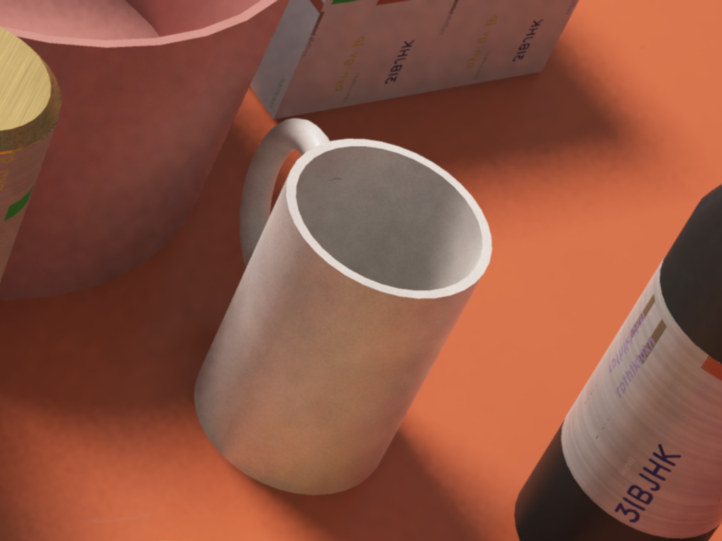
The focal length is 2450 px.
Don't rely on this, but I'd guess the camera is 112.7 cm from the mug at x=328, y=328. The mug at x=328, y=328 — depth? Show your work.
Actual size ≈ 6.6 cm
Edge pixels: (237, 288), (442, 347)
Size in pixels = sqrt((442 - 237)^2 + (347 - 288)^2) = 213 px
Depth = focal length * actual size / size in pixels = 2450 * 6.6 / 213 = 75.9 cm
